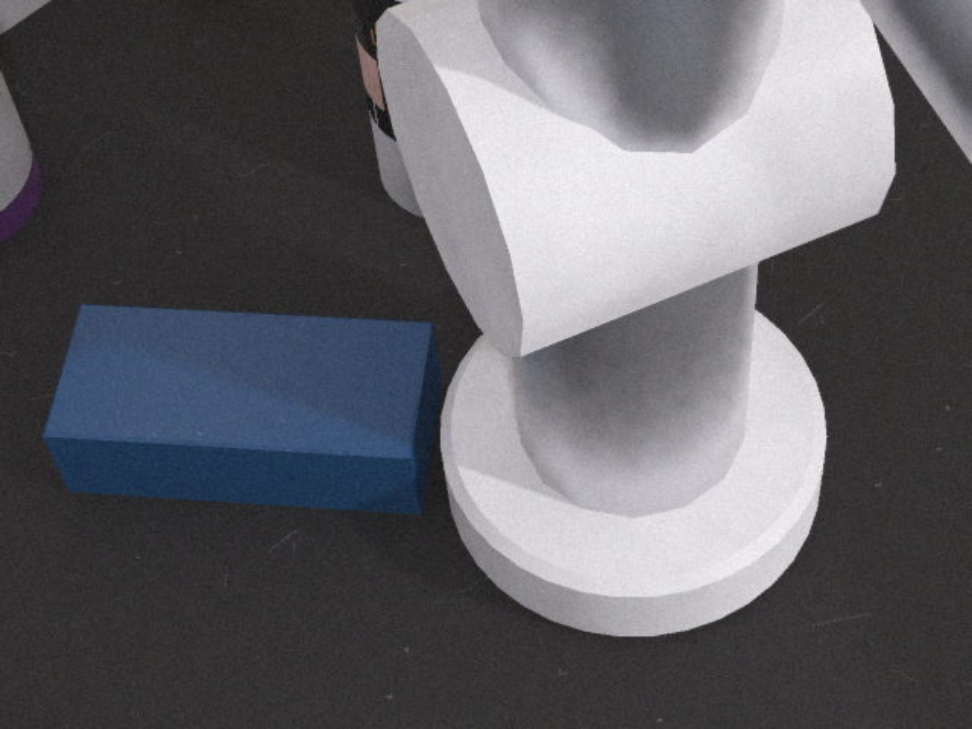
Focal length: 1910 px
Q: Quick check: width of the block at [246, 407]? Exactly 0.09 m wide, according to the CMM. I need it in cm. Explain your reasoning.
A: Real size ≈ 9.0 cm (from the question)
No estimate is needed, so the answer is 9.0 cm.
